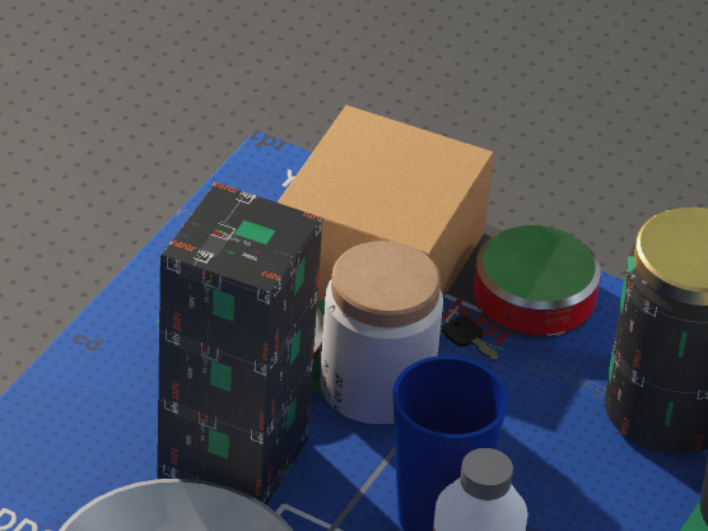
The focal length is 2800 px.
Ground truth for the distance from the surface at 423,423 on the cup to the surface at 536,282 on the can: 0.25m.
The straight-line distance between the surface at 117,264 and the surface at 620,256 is 0.75m.
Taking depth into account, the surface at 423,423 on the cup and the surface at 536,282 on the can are 0.25m apart.
